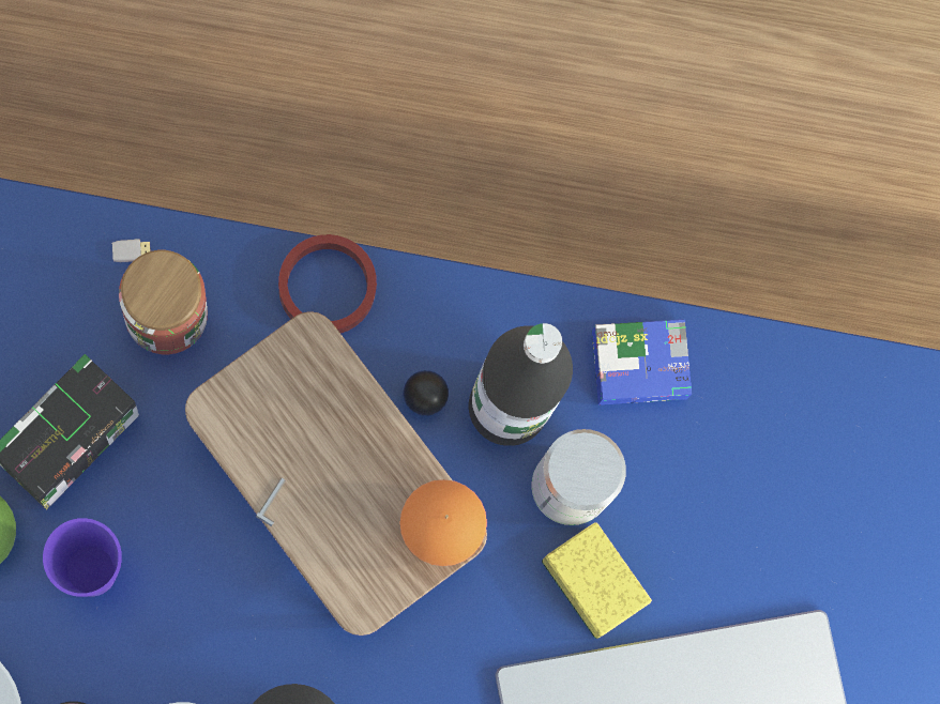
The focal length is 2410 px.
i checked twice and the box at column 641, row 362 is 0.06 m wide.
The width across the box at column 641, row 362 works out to 0.06 m.
